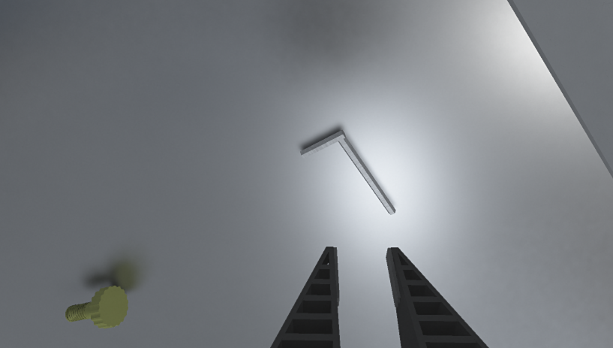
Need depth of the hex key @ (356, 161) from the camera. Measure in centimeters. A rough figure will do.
19

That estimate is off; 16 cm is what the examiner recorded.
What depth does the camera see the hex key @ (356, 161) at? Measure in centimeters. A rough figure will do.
16

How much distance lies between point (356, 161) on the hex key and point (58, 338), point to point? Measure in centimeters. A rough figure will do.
27

